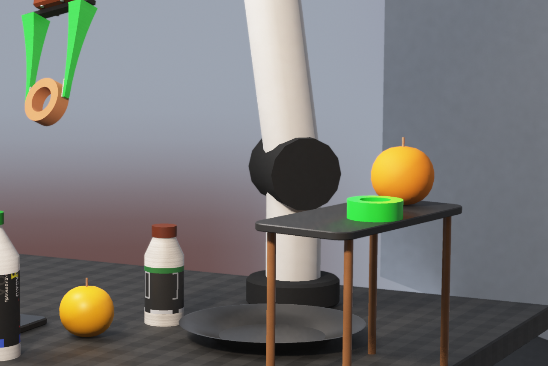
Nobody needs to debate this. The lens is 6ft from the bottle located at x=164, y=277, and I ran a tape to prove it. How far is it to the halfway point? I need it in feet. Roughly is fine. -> 3
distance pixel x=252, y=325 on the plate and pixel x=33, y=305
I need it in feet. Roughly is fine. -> 1
